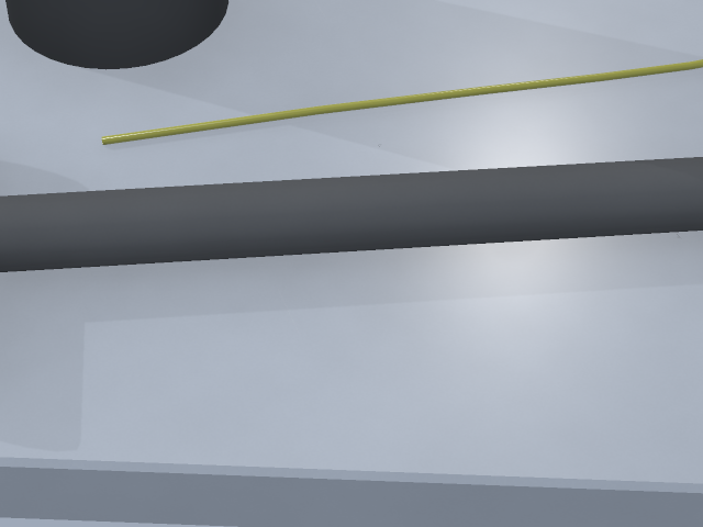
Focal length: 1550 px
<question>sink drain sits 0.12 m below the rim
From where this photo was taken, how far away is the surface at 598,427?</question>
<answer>0.471 m</answer>
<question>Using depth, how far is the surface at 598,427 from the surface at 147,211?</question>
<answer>0.158 m</answer>
